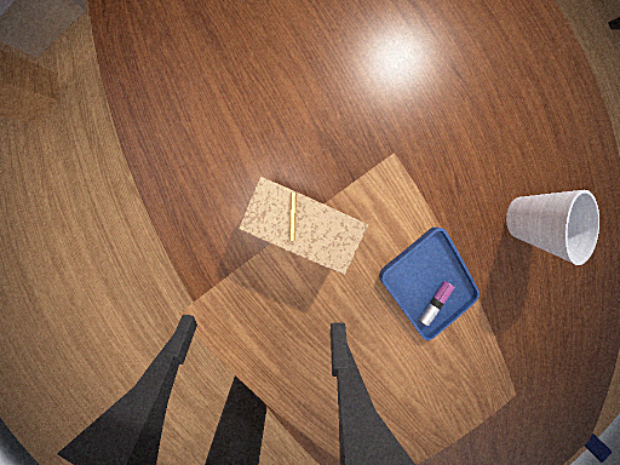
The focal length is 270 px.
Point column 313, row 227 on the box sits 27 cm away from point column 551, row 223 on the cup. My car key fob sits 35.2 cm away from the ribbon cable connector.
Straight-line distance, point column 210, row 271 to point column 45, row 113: 175.1 cm.
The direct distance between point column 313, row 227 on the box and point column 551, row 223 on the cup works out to 27 cm.
